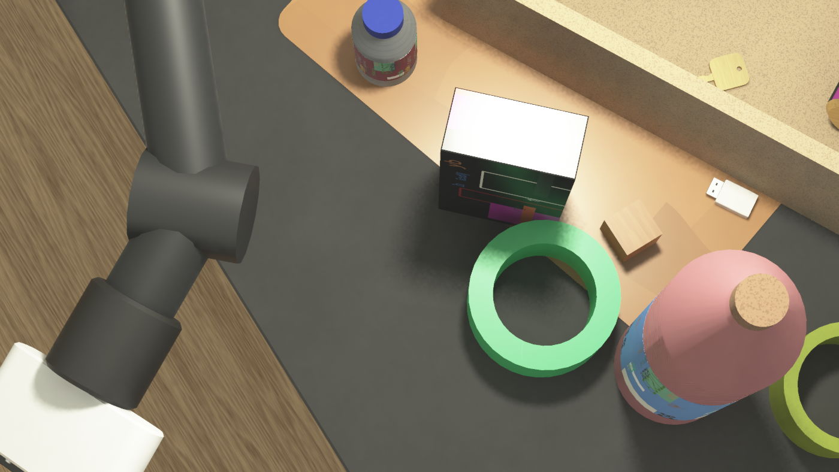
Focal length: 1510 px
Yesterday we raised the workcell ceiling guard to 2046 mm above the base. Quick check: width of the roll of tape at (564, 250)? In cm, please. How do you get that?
Depth: about 110.1 cm
Endpoints: (471, 274), (615, 322)
Apparent span = sqrt((615 - 471)^2 + (322 - 274)^2) = 152 px
Actual span = depth * apparent span / focal length = 110.1 * 152 / 1510 = 11.1 cm
